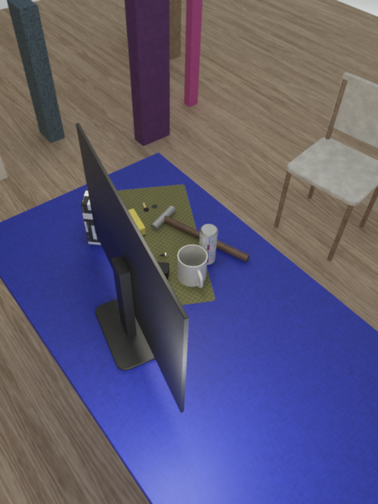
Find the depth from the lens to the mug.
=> I'd say 54.4 inches.
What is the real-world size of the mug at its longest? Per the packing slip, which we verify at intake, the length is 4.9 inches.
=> 4.9 inches.
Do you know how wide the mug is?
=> 3.3 inches wide.
